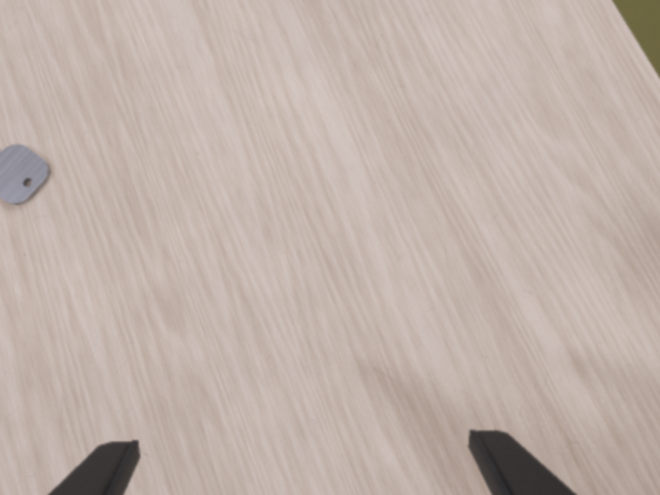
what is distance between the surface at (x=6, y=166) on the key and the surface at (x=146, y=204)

6.2 cm.

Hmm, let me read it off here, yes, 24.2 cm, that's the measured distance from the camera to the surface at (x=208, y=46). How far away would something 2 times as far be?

48.4 cm.

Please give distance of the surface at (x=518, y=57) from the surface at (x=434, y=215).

8.9 cm.

